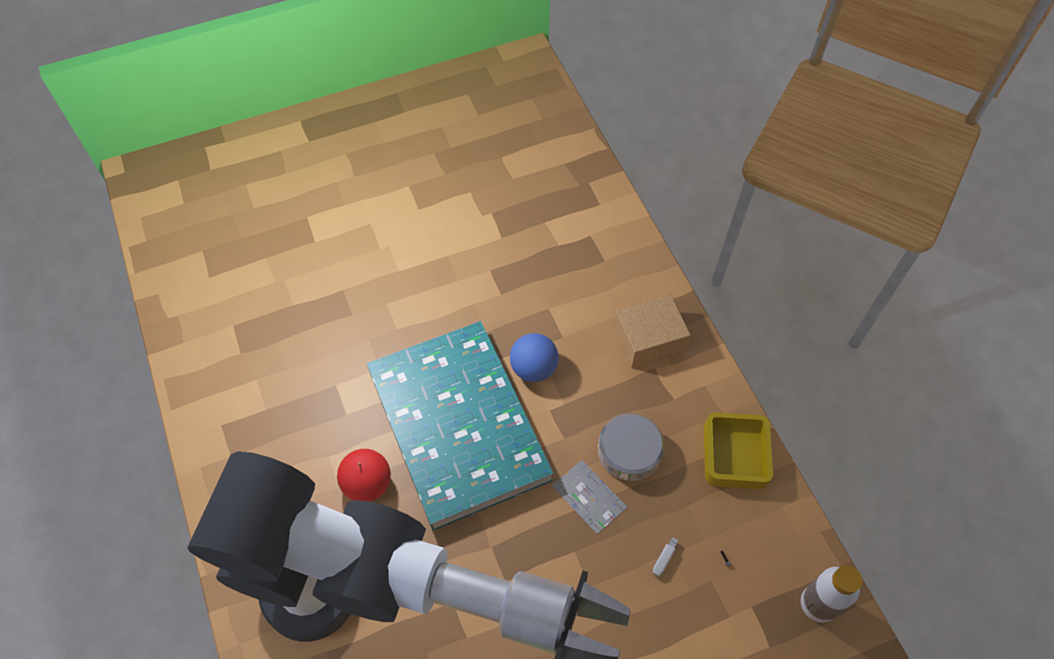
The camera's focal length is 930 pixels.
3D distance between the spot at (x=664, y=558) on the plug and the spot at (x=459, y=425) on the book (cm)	31.2
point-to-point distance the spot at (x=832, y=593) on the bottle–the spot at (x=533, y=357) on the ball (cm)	46.3
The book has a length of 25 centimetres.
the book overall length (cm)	25
